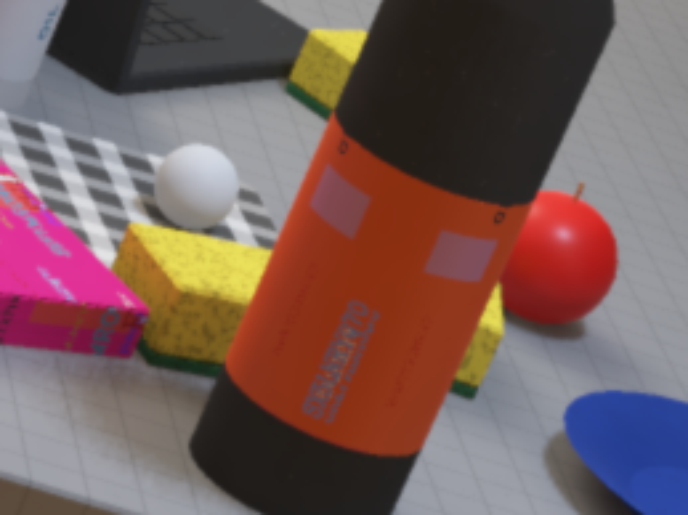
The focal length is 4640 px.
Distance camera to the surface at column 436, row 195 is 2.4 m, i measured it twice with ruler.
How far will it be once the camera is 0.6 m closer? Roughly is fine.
1.8 m.

